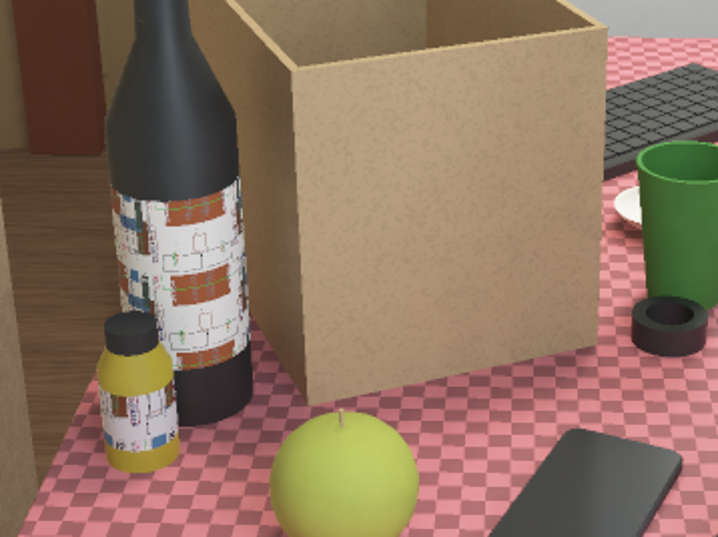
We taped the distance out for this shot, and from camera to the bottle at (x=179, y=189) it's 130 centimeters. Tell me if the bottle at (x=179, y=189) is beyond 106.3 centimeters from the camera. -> yes
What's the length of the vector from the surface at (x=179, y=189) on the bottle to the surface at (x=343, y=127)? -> I get 14 centimeters.
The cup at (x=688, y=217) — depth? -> The camera is 148.9 centimeters from the cup at (x=688, y=217).
